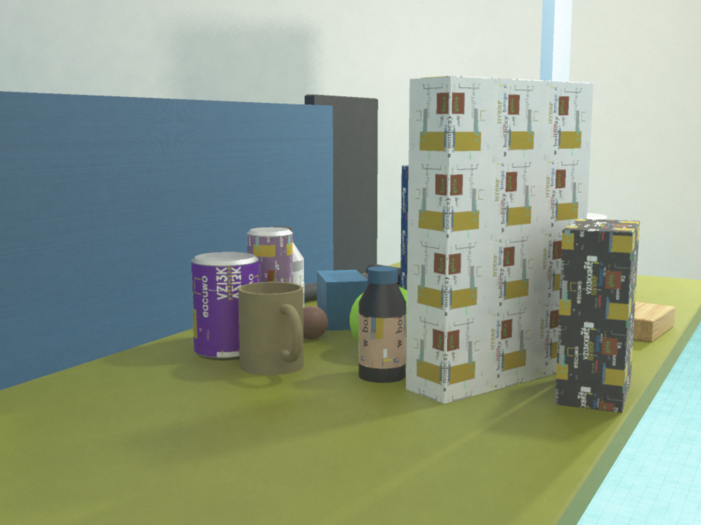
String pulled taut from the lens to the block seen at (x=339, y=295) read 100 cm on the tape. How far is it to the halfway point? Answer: Going by the figure you gave, it's 50 cm.
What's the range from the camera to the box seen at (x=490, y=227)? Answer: It's 74.4 cm away.
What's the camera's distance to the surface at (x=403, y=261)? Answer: 103.5 cm.
